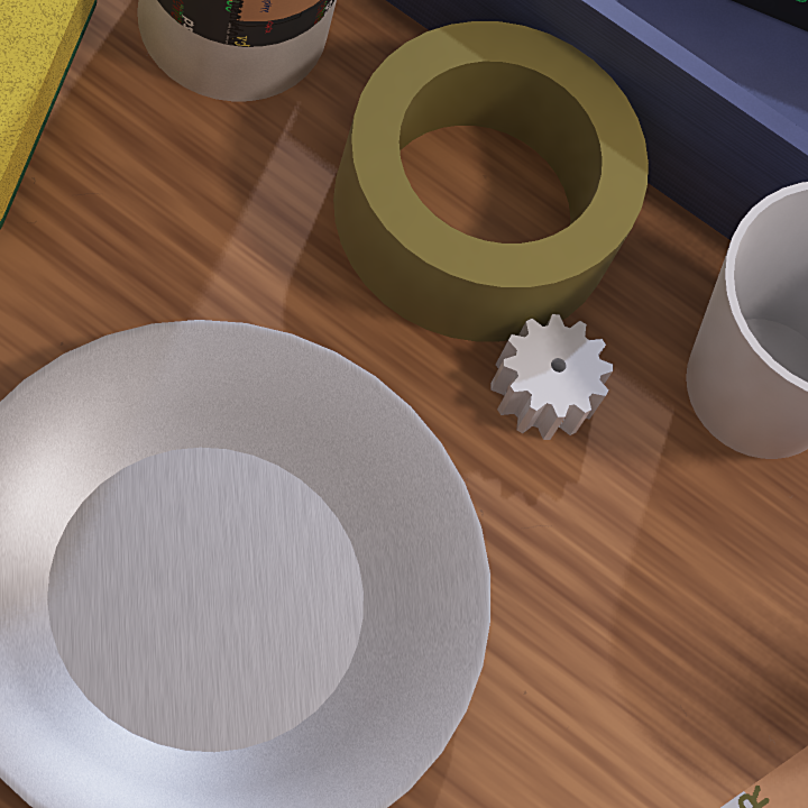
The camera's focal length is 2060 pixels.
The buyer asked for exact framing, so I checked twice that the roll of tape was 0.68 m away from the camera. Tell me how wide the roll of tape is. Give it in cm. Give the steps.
Distance from the camera: about 68.0 cm (as stated)
Edges: (354, 115), (619, 247)
Size in pixels = sqrt((619 - 354)^2 + (247 - 115)^2) = 296 px
Real size = distance from the camera * size in pixels / focal length = 68.0 * 296 / 2060 = 9.8 cm
